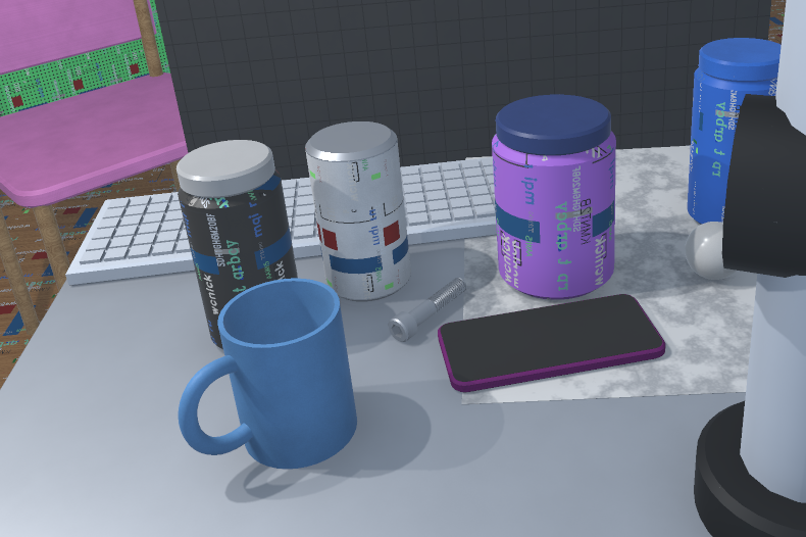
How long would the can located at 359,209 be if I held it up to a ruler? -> About 5.2 inches.
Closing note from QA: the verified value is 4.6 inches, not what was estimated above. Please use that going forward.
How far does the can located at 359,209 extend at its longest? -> It's 4.6 inches long.
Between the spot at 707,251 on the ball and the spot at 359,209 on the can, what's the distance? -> 8.7 inches
